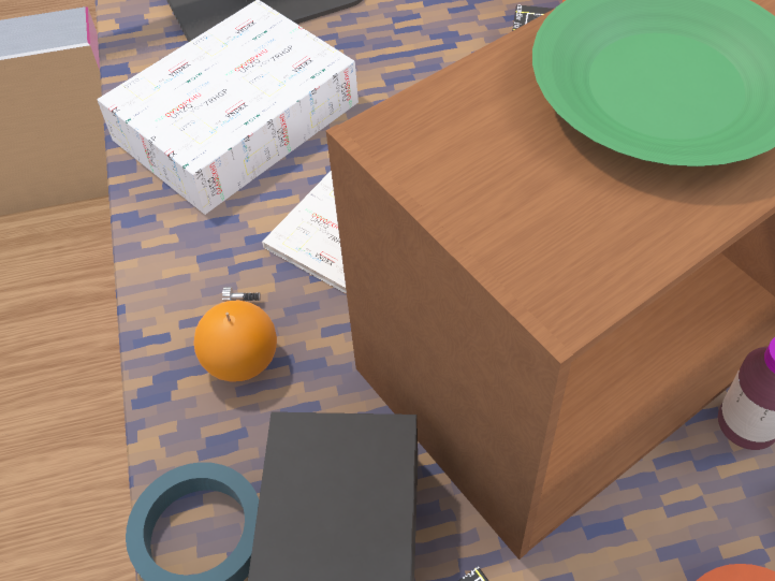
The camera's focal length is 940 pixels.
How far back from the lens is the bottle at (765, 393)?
71.3 centimeters from the camera.
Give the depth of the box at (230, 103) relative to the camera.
It's 93.6 centimeters away.
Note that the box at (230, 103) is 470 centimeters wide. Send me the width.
I think there's been a mix-up: it looks like 22.3 centimeters, not 470 centimeters.
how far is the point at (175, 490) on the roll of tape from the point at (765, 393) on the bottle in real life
46.2 centimeters or so.
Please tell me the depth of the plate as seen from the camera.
61.5 centimeters from the camera.
